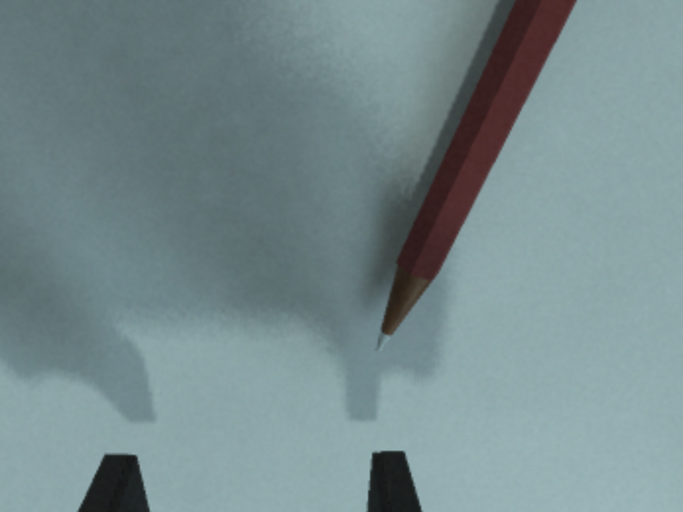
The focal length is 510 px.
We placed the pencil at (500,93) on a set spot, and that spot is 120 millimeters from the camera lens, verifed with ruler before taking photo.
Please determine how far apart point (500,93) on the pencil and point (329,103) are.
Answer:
40 millimeters
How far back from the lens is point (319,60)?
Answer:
125 millimeters
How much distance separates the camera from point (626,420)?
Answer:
186 millimeters
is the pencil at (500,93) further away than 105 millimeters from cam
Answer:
Yes
